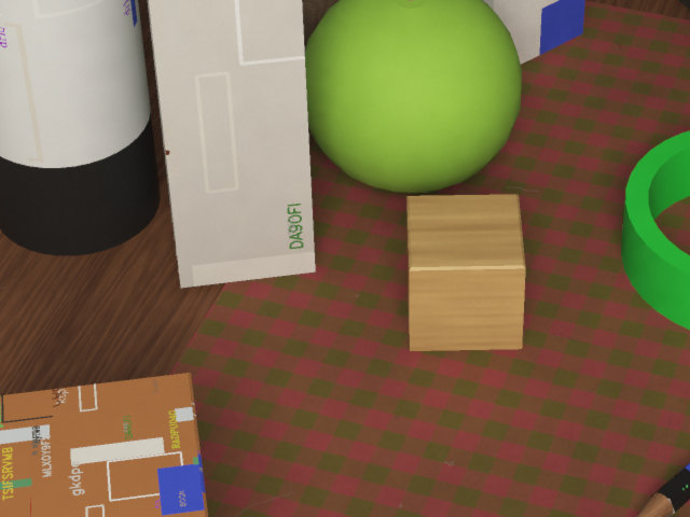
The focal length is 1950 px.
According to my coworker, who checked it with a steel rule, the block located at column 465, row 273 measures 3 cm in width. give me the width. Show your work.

Physical span ≈ 3.0 cm (from the question)
There's nothing to calculate: the width is 3.0 cm.
